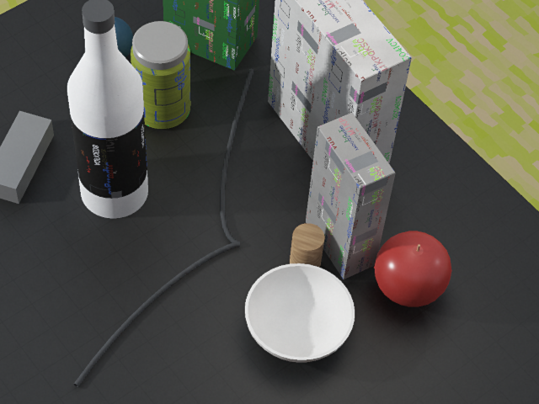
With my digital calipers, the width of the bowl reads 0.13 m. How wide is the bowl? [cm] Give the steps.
True size = 13.0 cm (given)
Answer: 13.0 cm
